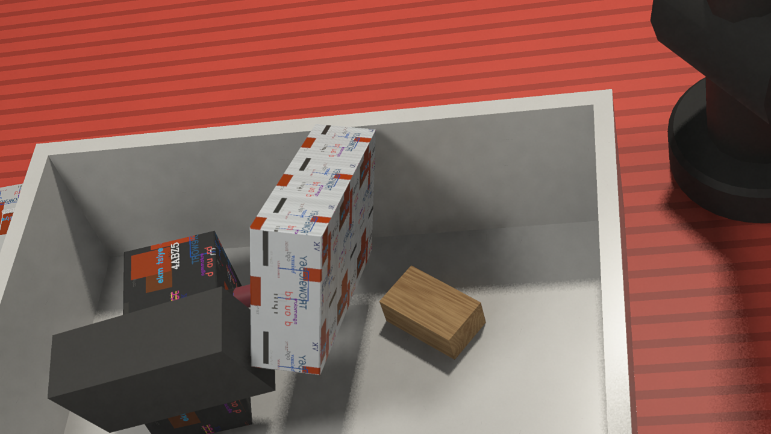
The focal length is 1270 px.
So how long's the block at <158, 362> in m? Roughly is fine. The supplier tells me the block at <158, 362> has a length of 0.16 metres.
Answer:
0.16 metres
